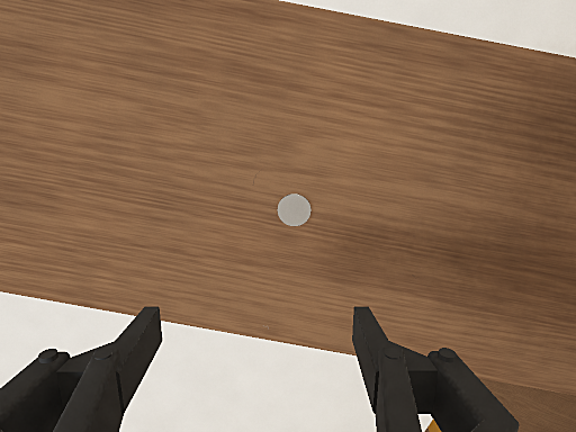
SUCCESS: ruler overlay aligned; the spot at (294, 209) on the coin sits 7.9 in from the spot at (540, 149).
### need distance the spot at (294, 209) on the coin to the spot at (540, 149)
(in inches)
7.9 in

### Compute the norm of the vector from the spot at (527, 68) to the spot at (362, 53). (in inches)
Approximately 4.8 in

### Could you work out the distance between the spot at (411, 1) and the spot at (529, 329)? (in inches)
Approximately 11.7 in

